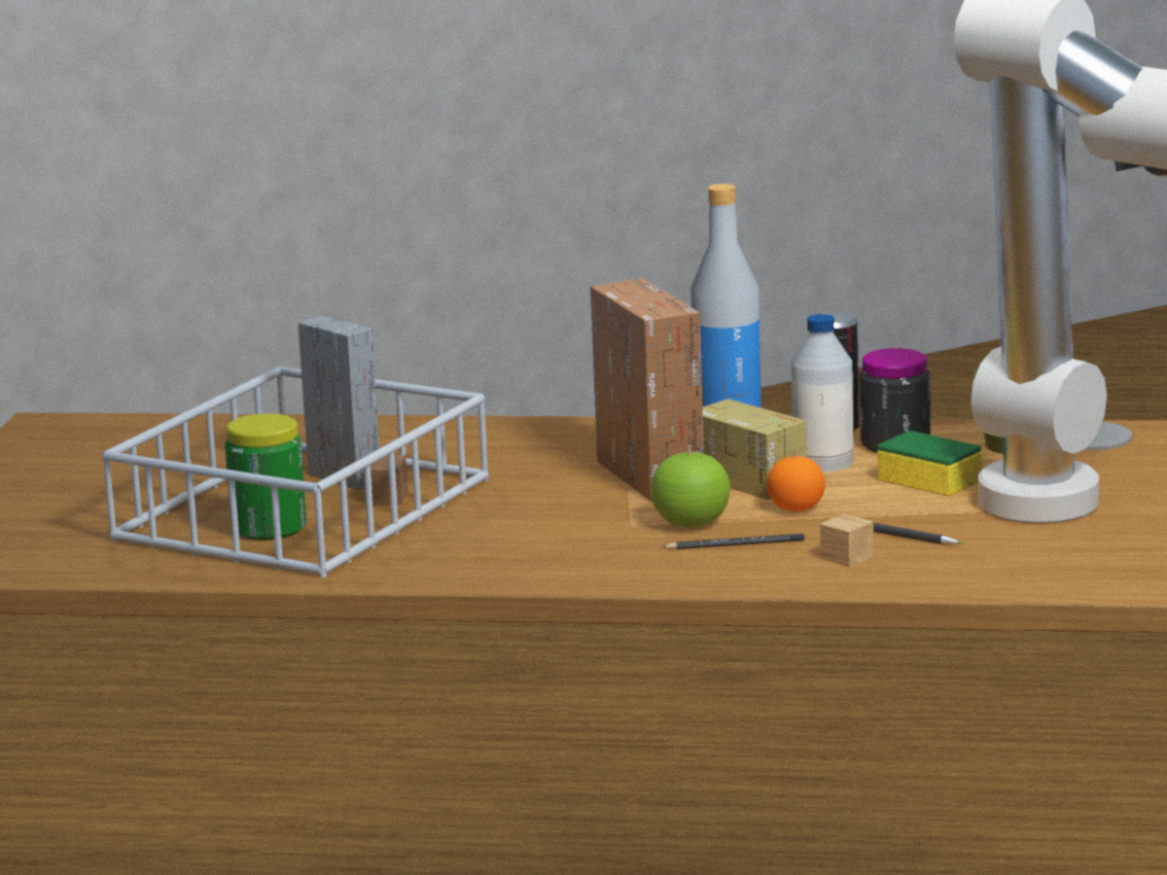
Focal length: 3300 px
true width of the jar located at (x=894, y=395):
0.08m
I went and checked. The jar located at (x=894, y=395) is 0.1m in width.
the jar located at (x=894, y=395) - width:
0.1m
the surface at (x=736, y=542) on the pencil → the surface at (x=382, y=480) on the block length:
0.53m
